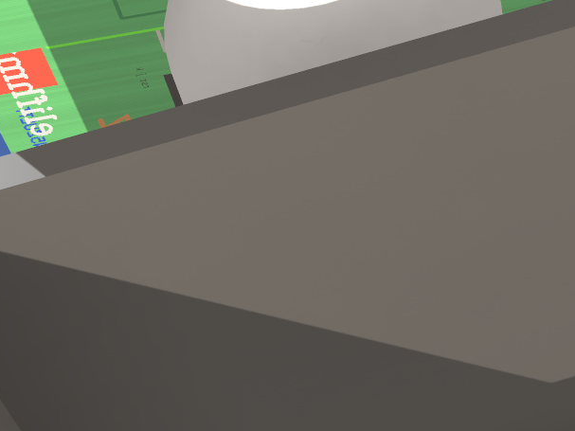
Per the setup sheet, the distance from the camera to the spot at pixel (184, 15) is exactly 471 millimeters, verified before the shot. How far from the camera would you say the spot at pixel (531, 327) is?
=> 531 millimeters
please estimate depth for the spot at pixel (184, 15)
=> 471 millimeters
